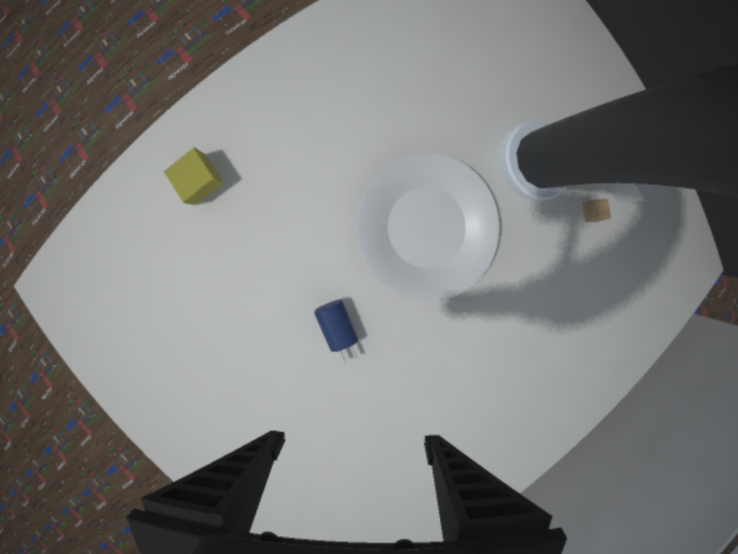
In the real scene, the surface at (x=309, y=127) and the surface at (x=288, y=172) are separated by 5.1 centimeters, point to point.
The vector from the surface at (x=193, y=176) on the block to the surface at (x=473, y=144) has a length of 28.9 centimeters.
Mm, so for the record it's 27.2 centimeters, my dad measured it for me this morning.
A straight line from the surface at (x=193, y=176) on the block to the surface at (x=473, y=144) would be 27.2 centimeters long.
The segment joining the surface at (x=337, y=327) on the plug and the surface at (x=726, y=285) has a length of 197.5 centimeters.
